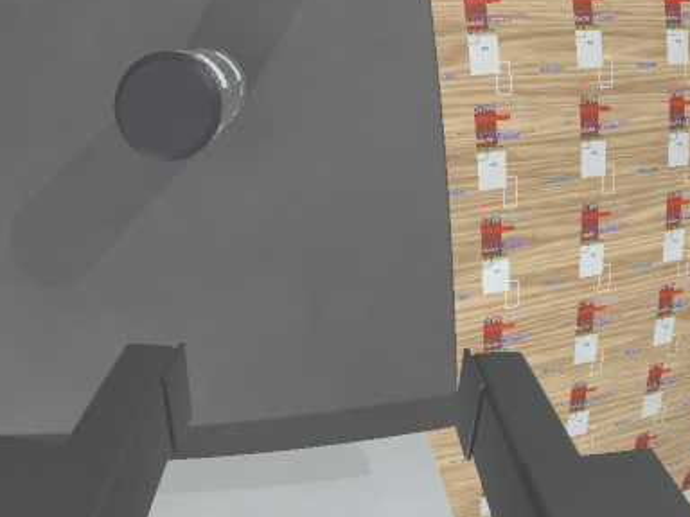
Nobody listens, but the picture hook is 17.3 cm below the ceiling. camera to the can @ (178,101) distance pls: 25 cm
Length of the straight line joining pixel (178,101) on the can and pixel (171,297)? 21.4 cm
